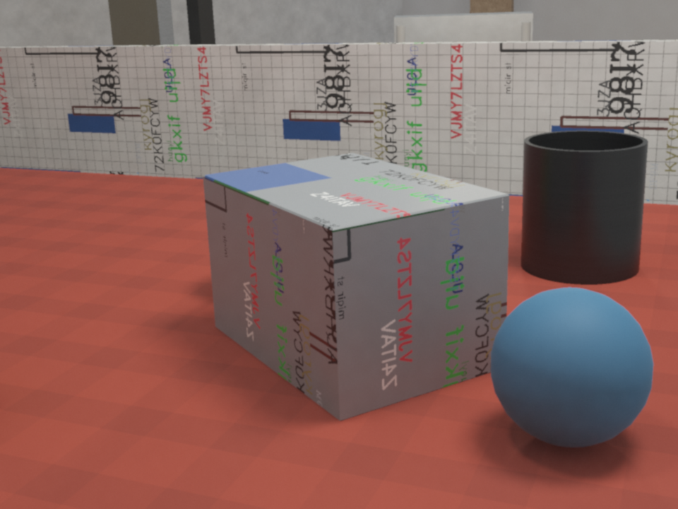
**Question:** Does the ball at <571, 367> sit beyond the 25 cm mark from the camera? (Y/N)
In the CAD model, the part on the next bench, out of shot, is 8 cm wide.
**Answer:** Y

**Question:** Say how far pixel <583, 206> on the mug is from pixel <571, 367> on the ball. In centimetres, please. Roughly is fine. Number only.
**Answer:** 23

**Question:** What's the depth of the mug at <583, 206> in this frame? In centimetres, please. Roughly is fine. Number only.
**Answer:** 55

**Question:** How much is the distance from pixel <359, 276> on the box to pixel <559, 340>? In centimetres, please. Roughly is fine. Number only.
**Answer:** 9

